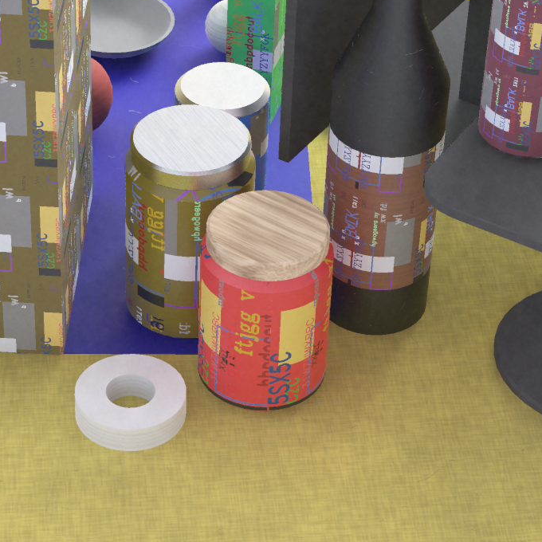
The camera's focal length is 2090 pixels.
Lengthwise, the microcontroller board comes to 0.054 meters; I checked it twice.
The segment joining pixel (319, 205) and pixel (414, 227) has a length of 0.2 meters.
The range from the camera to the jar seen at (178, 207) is 1.3 meters.
